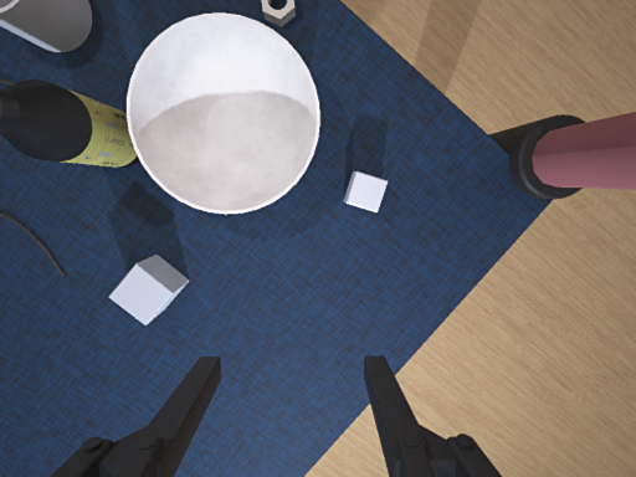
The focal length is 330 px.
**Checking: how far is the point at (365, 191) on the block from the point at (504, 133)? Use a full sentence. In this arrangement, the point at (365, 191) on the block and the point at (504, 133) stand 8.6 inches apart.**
As the crow flies, the point at (365, 191) on the block to the point at (504, 133) is 8.6 inches.

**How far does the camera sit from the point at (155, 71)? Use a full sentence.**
The camera sees the point at (155, 71) at a depth of 12.6 inches.

